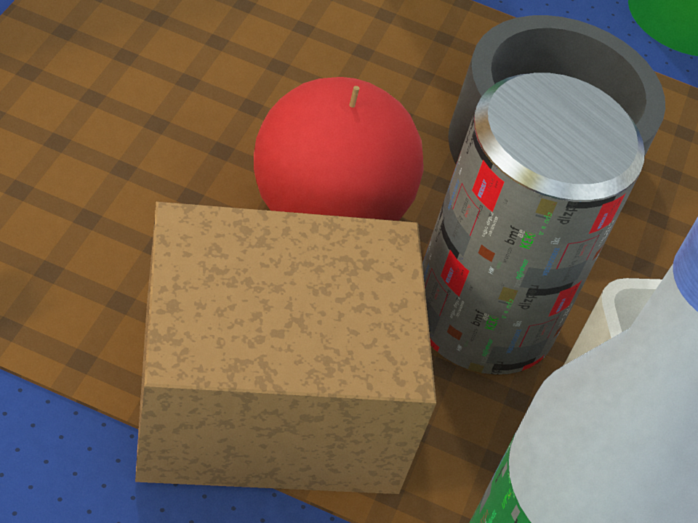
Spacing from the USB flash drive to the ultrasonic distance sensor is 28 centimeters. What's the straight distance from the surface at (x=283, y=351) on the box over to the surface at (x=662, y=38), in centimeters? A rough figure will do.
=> 36 centimeters.
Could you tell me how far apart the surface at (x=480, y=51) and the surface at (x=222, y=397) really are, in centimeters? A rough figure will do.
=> 25 centimeters.
